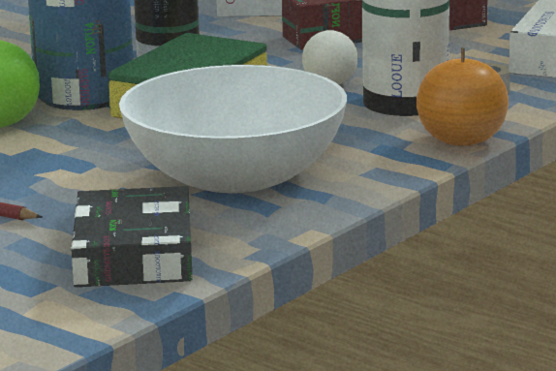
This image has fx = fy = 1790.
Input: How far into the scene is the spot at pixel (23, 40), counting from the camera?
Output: The depth is 1.516 metres.
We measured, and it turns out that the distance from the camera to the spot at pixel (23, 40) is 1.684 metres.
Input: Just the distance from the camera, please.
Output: From what you told me, 1.684 metres.
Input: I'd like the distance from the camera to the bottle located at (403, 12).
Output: 1.427 metres.
